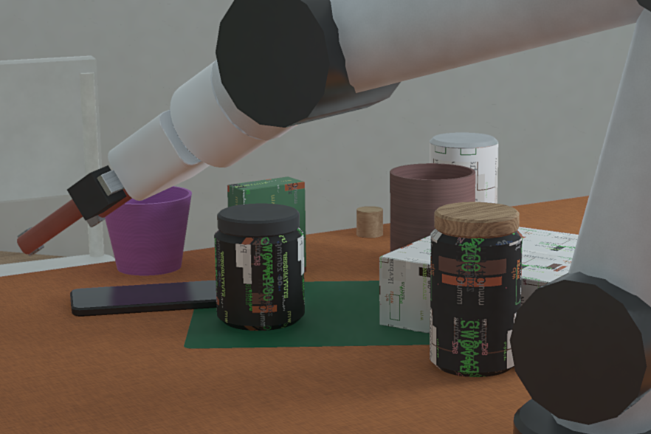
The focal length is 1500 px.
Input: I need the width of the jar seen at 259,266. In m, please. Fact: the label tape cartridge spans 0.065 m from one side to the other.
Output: approximately 0.08 m
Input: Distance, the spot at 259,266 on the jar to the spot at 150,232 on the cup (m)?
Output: approximately 0.22 m
